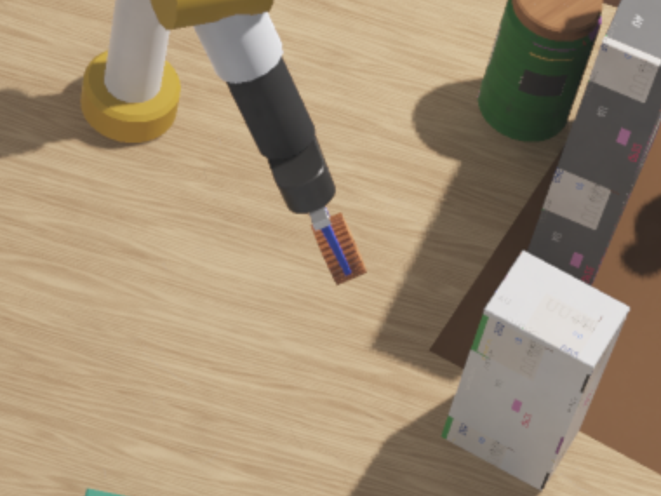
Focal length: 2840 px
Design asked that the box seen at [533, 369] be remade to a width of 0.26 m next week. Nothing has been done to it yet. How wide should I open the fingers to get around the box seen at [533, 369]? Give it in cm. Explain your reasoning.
Depth ≈ 211.4 cm
Edges: (474, 342), (591, 400)
Size in pixels = √((591 - 474)² + (400 - 342)²) = 131 px
Physical size = depth × size in pixels / focal length = 211.4 × 131 / 2840 = 9.8 cm
